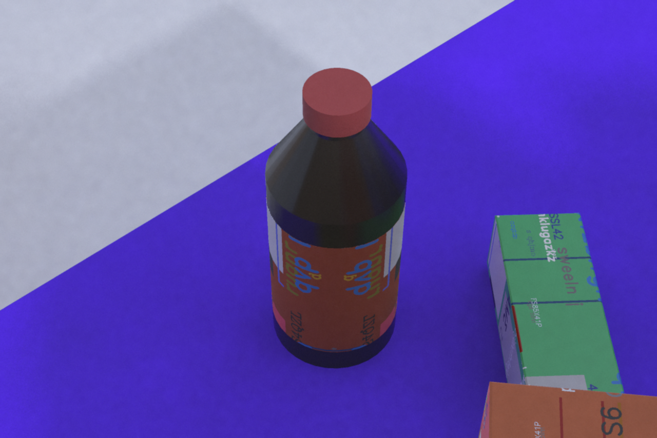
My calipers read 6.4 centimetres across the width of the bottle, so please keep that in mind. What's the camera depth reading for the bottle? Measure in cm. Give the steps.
Physical size = 6.4 cm (as stated)
Edges: (267, 218), (403, 218)
Size in the image = 403 - 267 = 136 px
Focal length ~ 1140 px
Depth = focal length * physical size / size in the image = 1140 * 6.4 / 136 = 53.6 cm
